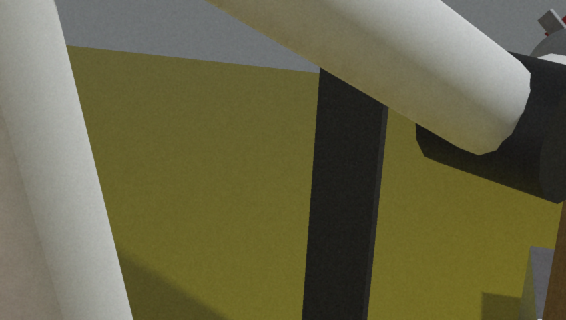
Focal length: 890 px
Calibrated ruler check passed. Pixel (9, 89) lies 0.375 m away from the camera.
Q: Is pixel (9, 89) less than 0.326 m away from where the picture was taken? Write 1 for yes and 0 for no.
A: 0
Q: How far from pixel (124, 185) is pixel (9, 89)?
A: It comes to 3.834 m.
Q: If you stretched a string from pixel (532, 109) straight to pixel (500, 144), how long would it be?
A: It comes to 0.033 m.
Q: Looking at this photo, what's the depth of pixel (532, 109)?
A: The depth is 0.593 m.
